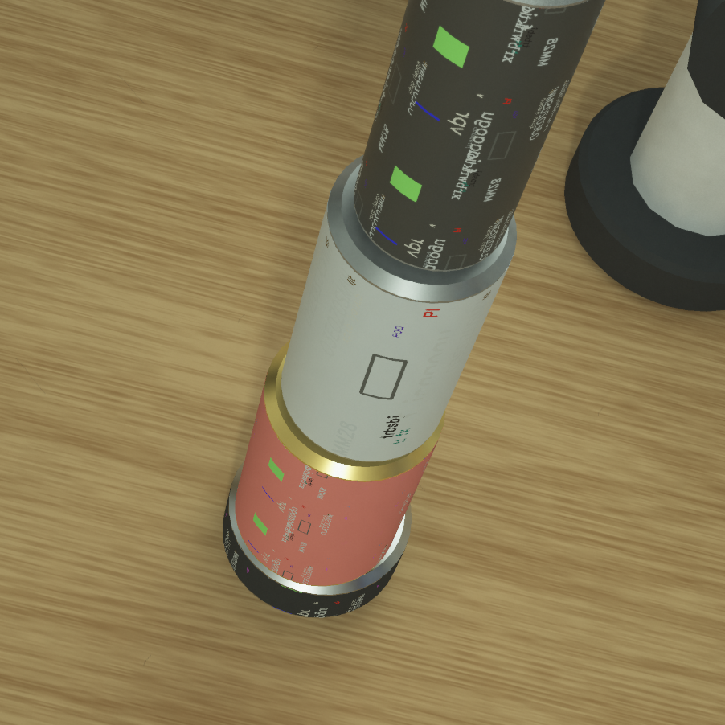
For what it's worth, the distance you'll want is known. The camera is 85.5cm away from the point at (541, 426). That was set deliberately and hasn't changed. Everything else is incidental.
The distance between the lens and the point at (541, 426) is 85.5cm.
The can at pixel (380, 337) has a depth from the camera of 58cm.
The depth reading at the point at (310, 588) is 75cm.
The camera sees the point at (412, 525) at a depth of 81.3cm.
